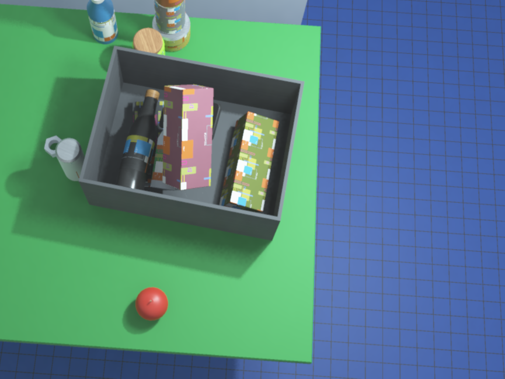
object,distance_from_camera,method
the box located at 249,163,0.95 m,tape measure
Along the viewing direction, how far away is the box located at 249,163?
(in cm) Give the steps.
Distance from the camera ≈ 95.0 cm (as stated)
No estimate is needed, so the answer is 95.0 cm.
